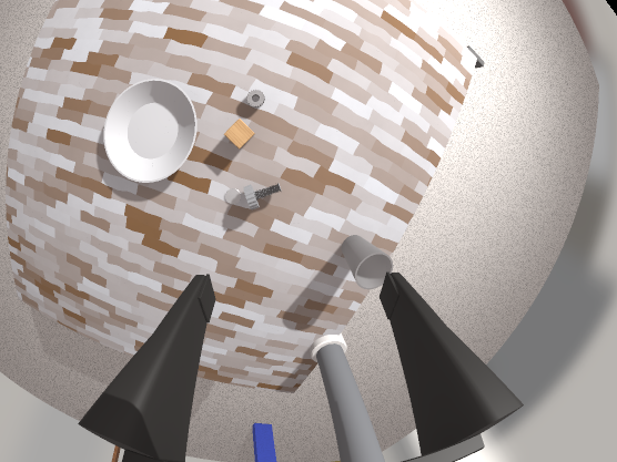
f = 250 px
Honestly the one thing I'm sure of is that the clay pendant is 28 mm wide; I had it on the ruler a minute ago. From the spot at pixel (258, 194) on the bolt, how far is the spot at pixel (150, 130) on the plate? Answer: 207 mm.
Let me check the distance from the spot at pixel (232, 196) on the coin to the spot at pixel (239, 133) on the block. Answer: 106 mm.
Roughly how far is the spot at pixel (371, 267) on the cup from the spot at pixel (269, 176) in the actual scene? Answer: 236 mm.
